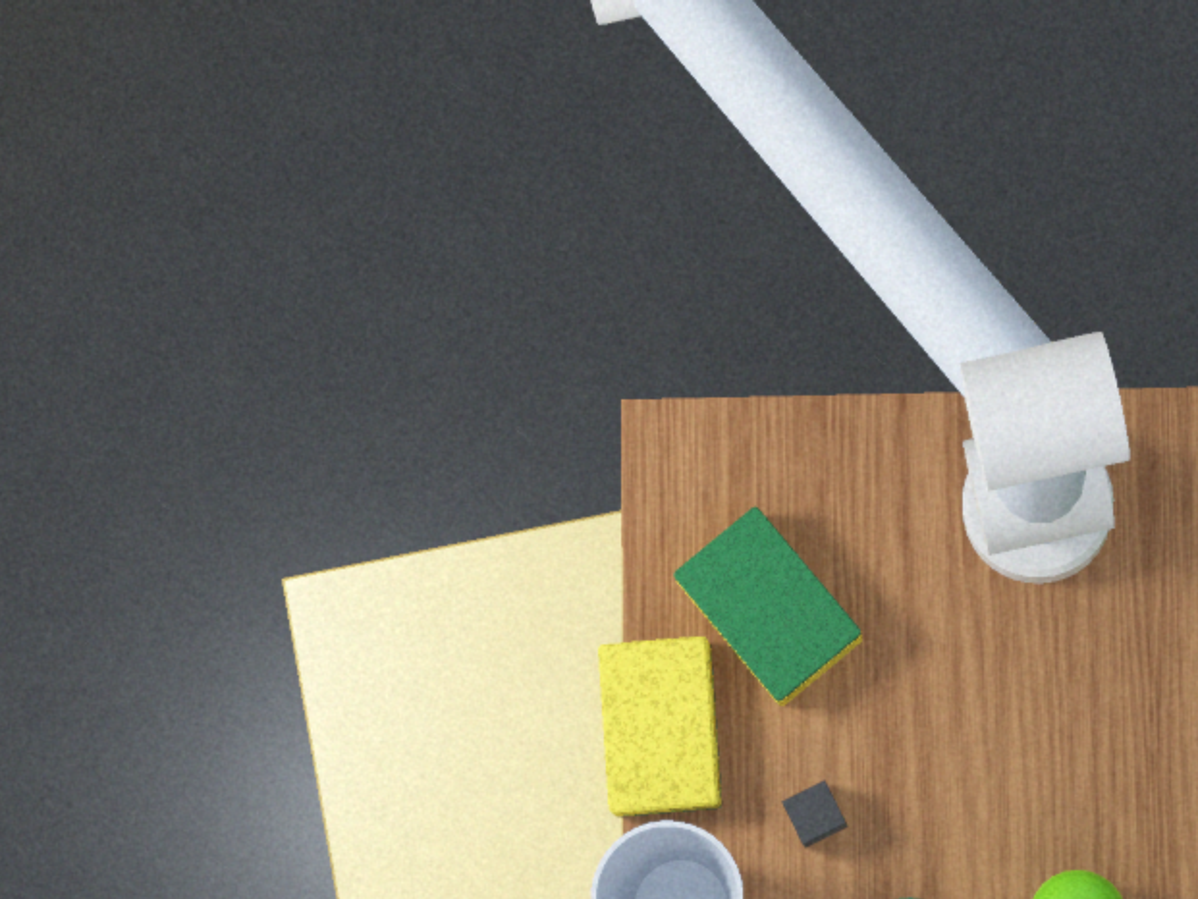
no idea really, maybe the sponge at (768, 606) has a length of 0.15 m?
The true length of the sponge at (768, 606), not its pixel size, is 0.11 m.
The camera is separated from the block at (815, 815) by 2.28 m.
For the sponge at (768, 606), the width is 0.07 m.
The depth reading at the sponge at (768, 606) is 2.3 m.
